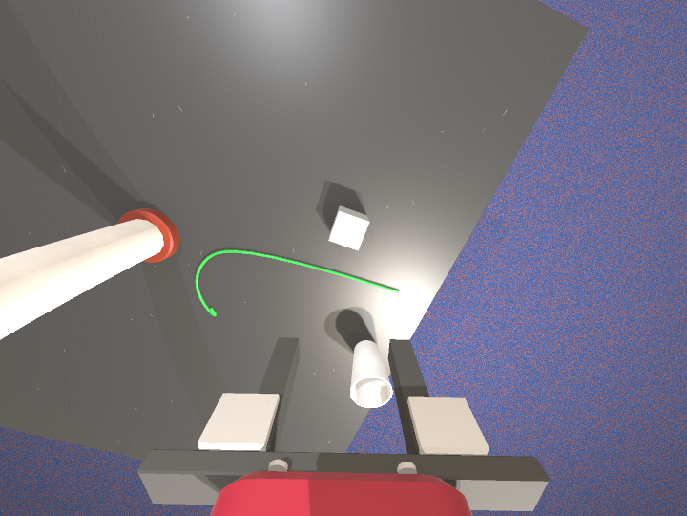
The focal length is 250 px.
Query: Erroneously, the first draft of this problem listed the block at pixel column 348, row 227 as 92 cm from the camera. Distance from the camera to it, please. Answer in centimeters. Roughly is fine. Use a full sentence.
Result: The block at pixel column 348, row 227 sits 38 cm from the camera.
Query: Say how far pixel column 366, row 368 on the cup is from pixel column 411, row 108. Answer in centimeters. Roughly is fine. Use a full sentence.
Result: The Euclidean distance from pixel column 366, row 368 on the cup to pixel column 411, row 108 measures 41 cm.
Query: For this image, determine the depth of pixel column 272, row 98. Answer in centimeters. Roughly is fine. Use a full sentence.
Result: The camera sees pixel column 272, row 98 at a depth of 37 cm.
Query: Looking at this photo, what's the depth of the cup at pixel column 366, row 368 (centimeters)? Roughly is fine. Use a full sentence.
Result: The distance between the lens and the cup at pixel column 366, row 368 is 43 cm.
